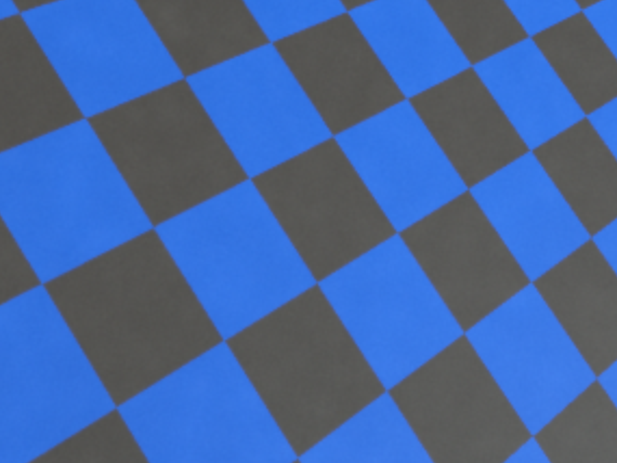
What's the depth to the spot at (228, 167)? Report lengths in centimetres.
14.3 cm, roughly.
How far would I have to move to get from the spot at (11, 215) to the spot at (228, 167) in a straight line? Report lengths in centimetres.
Roughly 3.6 cm.
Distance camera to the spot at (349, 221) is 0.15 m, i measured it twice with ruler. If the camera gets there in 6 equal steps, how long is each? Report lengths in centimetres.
Going by the figure you gave, it's 2.5 cm.
